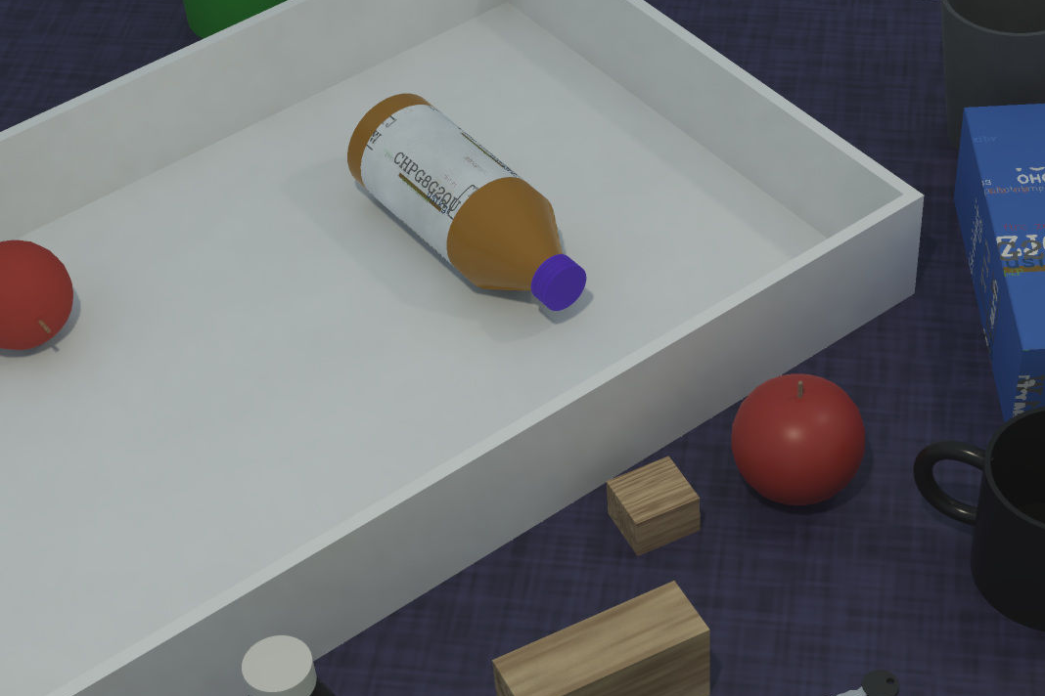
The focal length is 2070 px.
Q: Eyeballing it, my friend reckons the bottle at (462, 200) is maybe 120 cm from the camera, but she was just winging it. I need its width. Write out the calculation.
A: Depth ~ 120.5 cm
Endpoints: (435, 249), (505, 165)
Size in the image = sqrt((505 - 435)**2 + (249 - 165)**2) = 109 px
Physical size = depth * size in the image / focal length = 120.5 * 109 / 2070 = 6.3 cm
